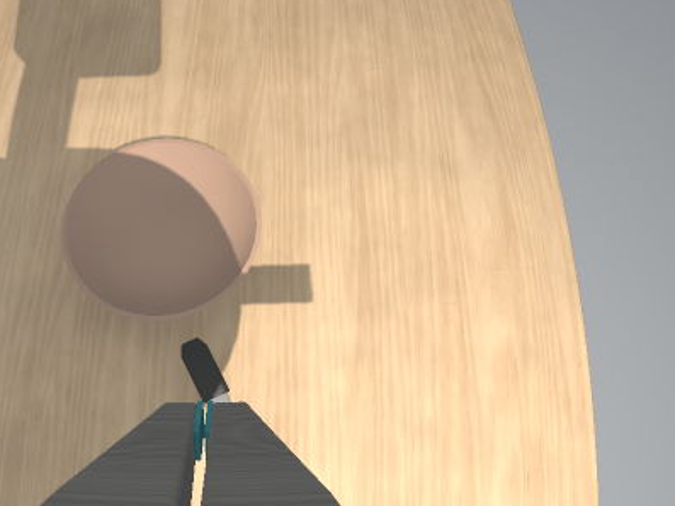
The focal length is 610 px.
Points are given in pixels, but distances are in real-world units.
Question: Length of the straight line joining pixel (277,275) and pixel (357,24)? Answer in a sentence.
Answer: The distance is about 221 mm.

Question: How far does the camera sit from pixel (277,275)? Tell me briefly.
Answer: Depth: 368 mm.

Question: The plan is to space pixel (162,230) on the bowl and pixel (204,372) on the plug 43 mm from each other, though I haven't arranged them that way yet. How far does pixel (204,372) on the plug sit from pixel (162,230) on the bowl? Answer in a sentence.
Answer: They're about 95 mm apart.

